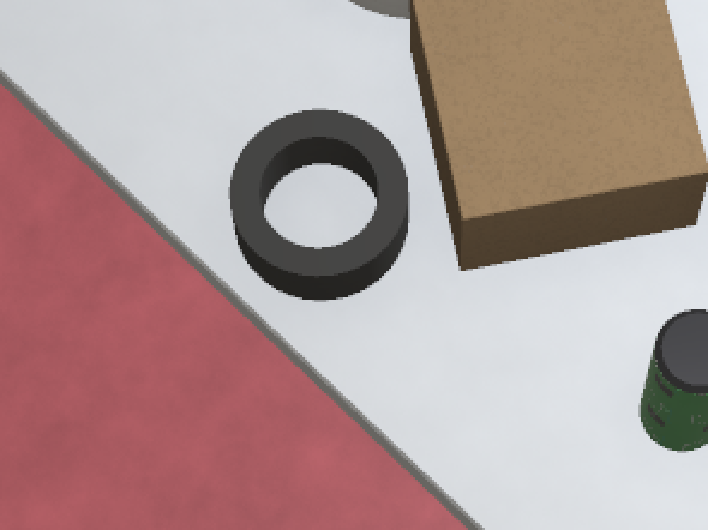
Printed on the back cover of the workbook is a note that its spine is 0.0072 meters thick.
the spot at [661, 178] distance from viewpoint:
1.8 meters
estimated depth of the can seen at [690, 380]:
1.7 meters
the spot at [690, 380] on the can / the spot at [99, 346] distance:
0.9 meters
